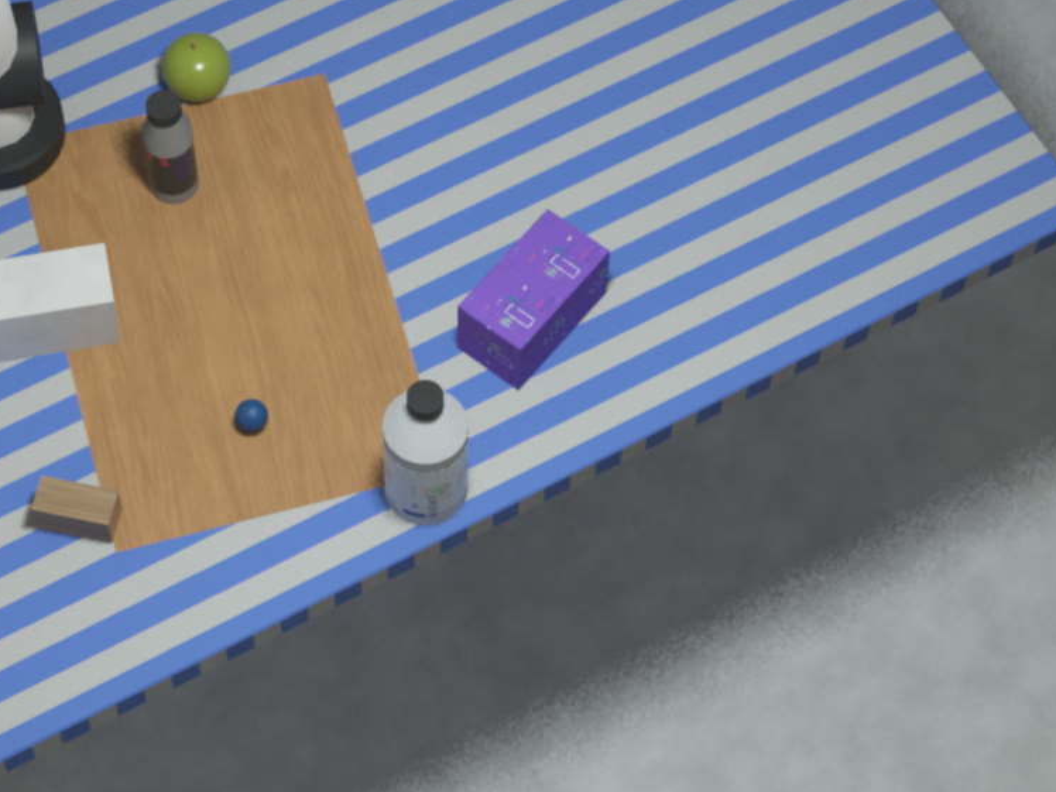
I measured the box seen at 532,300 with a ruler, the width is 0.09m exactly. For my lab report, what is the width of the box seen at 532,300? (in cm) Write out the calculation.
Actual span ≈ 9.0 cm, as given
Answer: 9.0 cm
